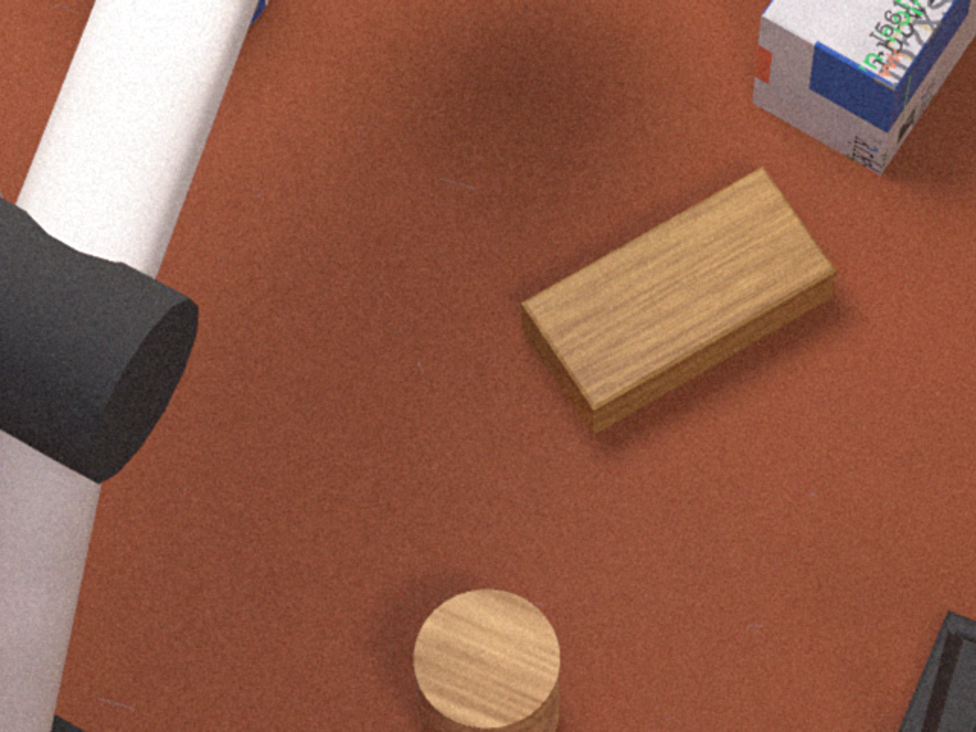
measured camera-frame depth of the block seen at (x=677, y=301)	6 ft
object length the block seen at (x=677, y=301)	0.4 ft
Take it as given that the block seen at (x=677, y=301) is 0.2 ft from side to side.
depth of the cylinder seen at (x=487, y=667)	5.5 ft
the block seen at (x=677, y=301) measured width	0.2 ft
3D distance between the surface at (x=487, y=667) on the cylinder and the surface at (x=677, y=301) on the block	0.6 ft
